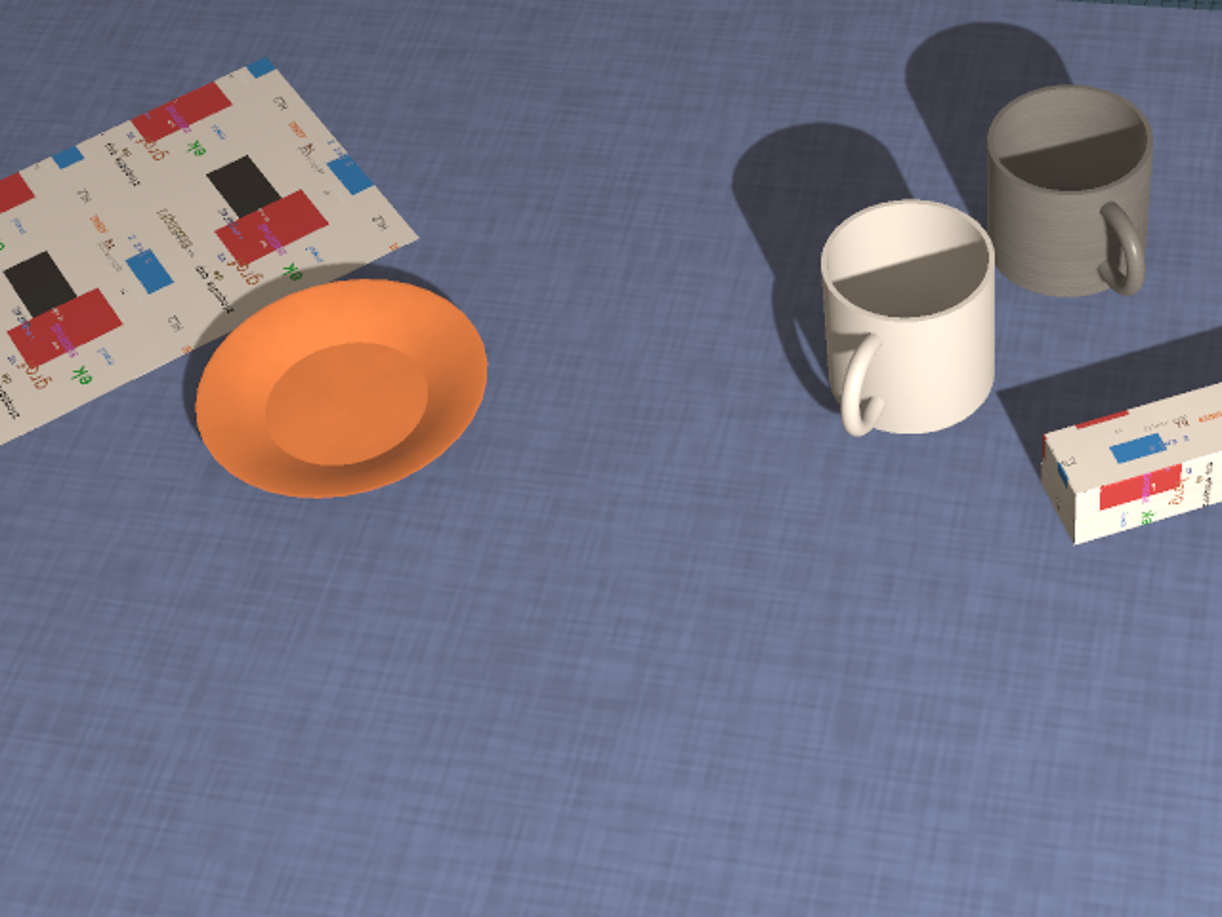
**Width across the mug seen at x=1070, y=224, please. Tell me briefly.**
It measures about 0.09 m.

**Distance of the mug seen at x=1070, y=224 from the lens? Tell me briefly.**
I'd estimate 1.35 m.

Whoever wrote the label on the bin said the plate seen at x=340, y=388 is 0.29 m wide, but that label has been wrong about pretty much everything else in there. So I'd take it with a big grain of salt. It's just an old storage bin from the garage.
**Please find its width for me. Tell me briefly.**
It's about 0.16 m across.

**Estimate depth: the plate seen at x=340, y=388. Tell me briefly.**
Roughly 1.4 m.

